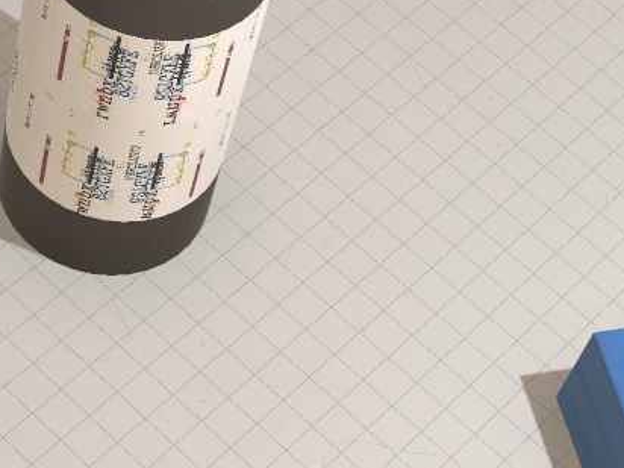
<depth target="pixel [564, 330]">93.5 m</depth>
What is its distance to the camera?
Roughly 93.5 cm. The 93.5 m figure must have the wrong number or unit.
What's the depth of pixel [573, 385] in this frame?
roughly 89.8 cm
